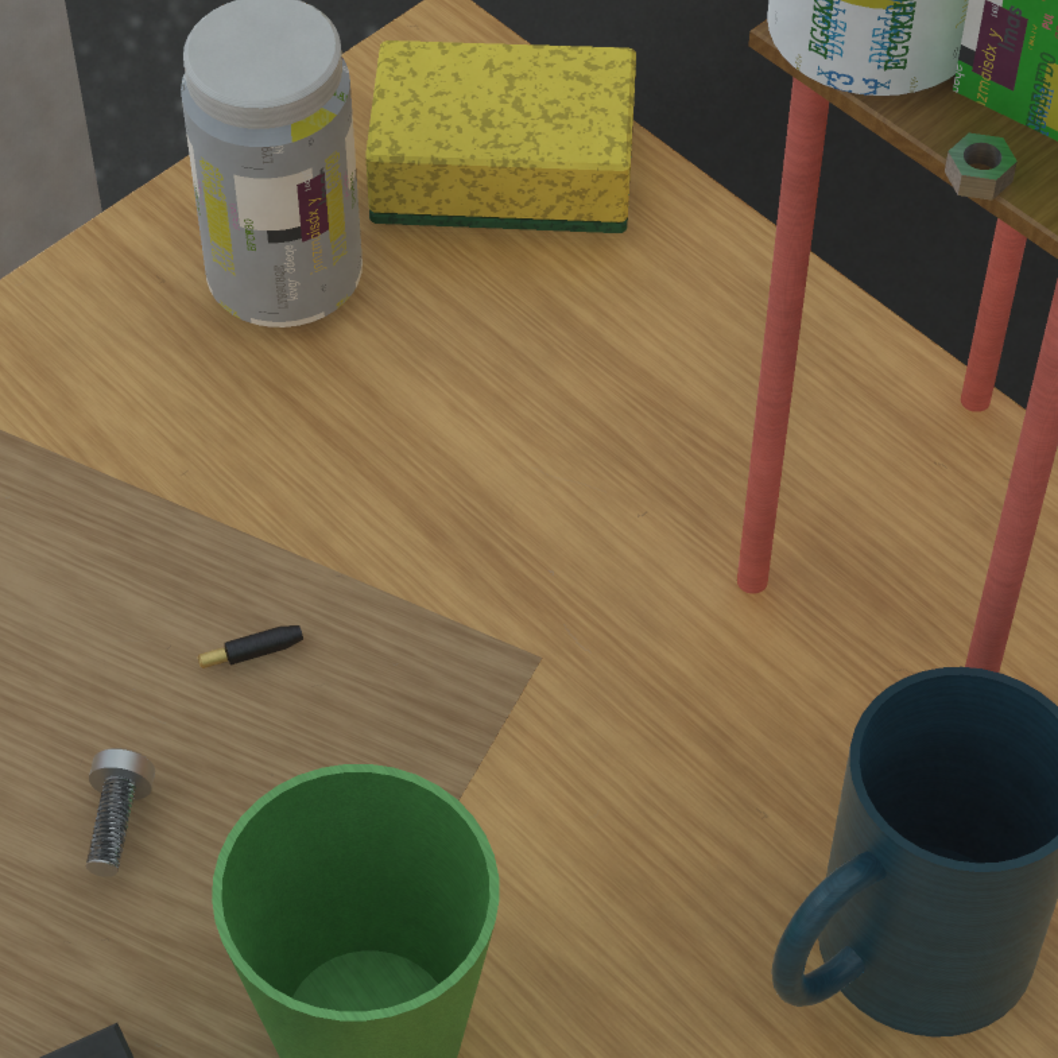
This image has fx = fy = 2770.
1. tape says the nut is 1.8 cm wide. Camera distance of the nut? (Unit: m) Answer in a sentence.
The range from the camera to the nut is 0.753 meters.
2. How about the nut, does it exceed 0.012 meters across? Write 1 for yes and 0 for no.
1
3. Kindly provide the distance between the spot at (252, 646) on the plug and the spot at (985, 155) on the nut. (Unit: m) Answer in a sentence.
The vector from the spot at (252, 646) on the plug to the spot at (985, 155) on the nut has a length of 0.357 meters.
